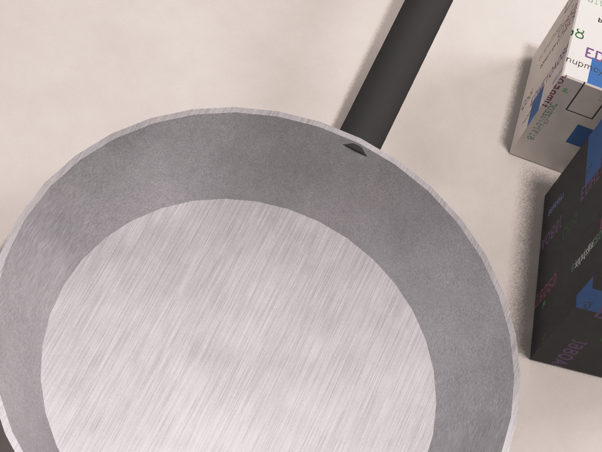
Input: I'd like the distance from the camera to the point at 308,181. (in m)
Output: 0.772 meters
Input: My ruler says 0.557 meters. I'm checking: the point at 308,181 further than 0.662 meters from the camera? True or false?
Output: false
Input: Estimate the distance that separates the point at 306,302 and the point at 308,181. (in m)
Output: 0.043 meters
